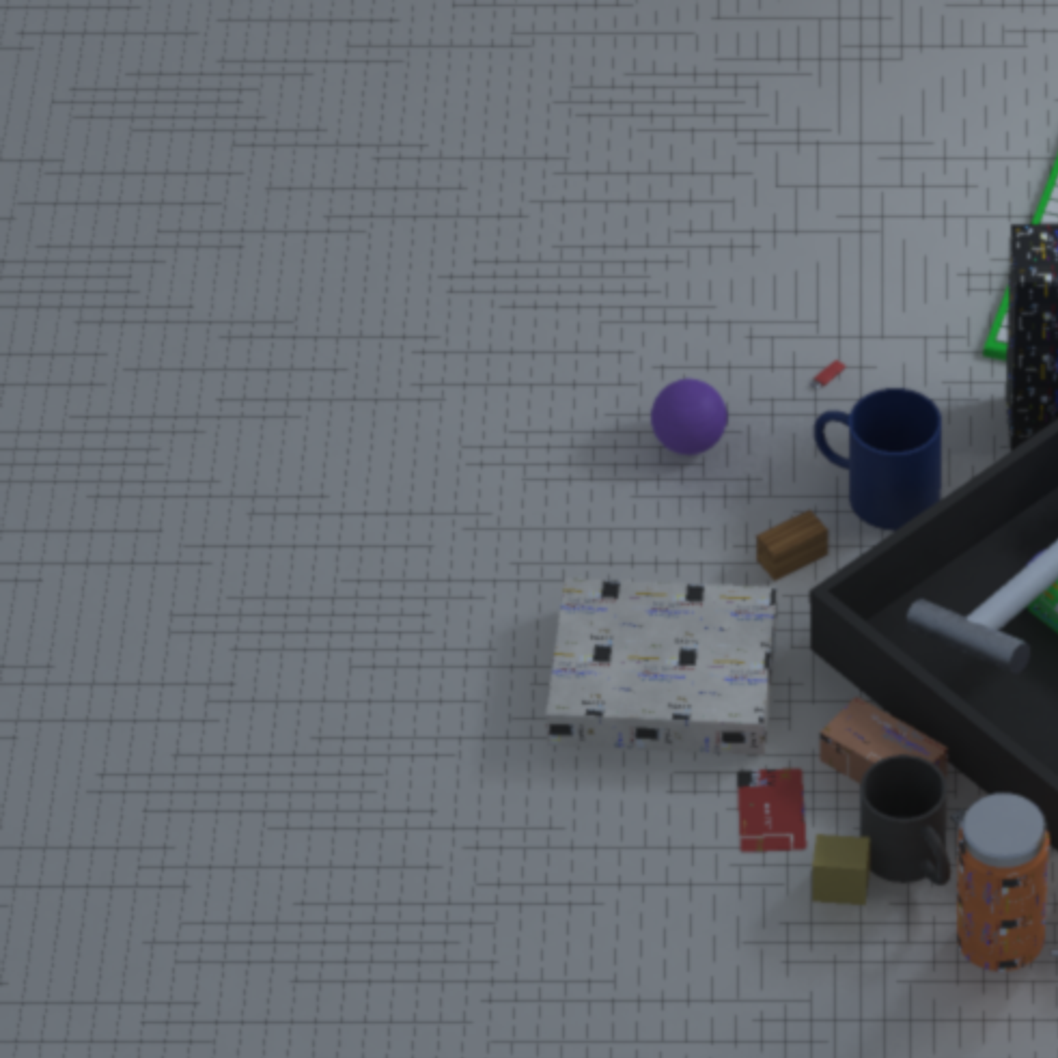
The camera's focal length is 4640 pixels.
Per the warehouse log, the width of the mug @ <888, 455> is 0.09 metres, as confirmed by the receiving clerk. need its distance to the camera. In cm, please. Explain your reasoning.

True size = 9.0 cm (from the question)
Opposite edges: (849, 477), (941, 424)
Size in the image = √((941 - 849)² + (477 - 424)²) = 106 px
Distance from the camera = focal length · true size / size in the image = 4640 · 9.0 / 106 = 394.0 cm
